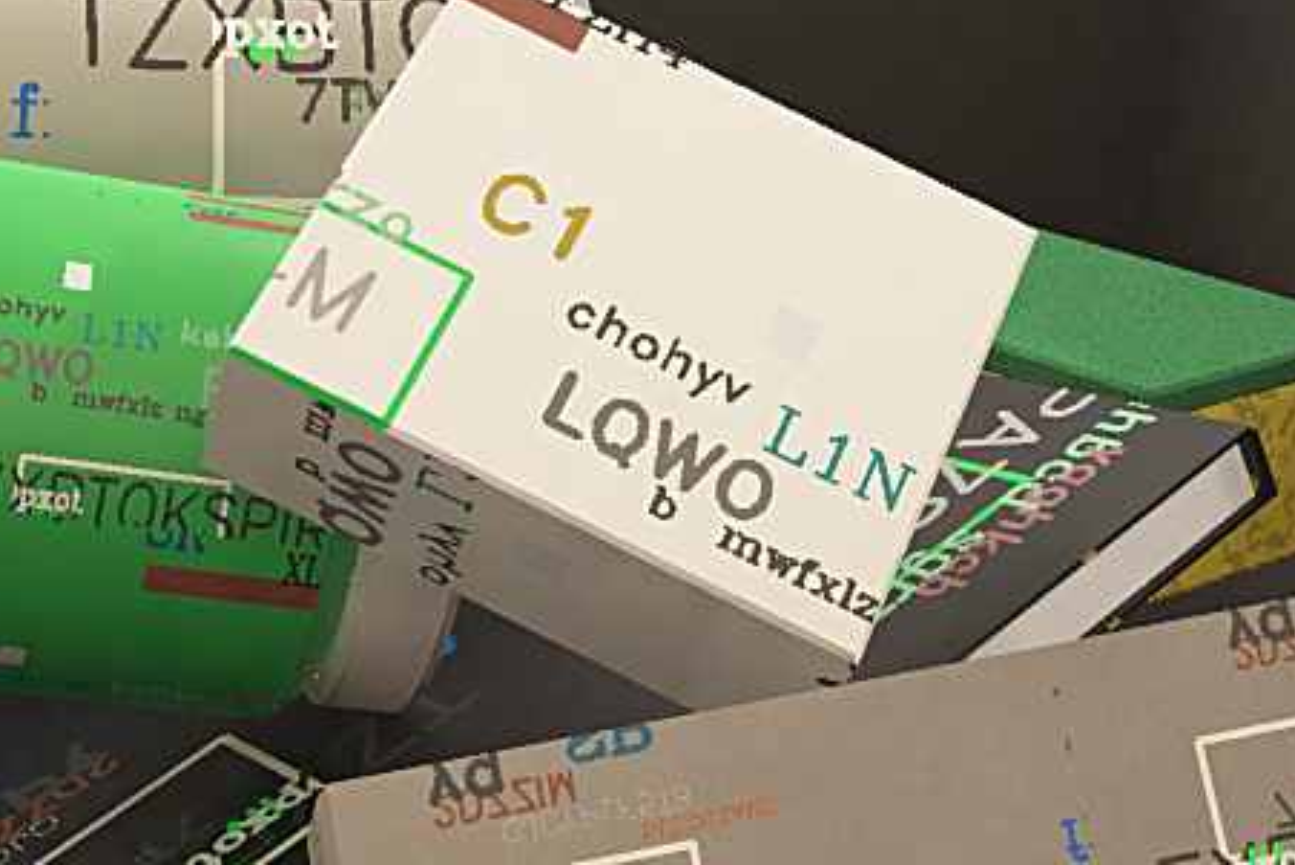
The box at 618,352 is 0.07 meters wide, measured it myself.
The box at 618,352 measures 0.07 meters across.
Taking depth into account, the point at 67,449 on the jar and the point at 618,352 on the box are 0.061 meters apart.
